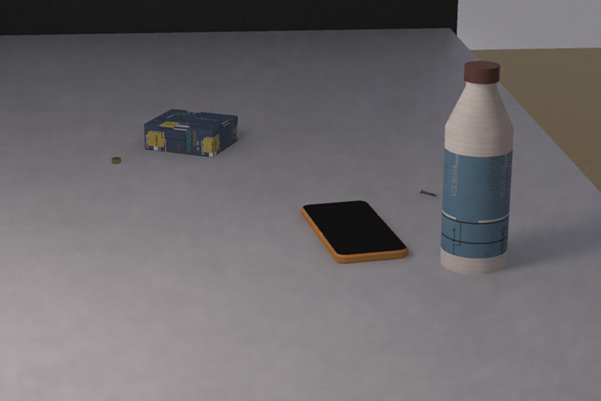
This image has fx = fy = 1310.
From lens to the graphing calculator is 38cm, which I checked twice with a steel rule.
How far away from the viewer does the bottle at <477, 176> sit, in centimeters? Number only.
111.2
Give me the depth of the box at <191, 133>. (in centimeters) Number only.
146.5
